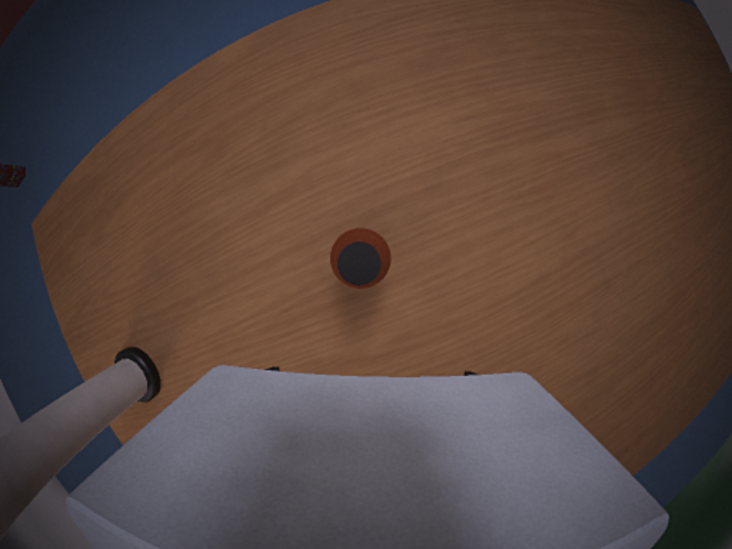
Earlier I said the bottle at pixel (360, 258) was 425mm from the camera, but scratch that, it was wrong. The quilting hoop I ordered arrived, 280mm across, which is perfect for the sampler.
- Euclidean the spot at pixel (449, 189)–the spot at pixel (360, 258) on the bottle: 178mm
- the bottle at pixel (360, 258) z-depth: 205mm
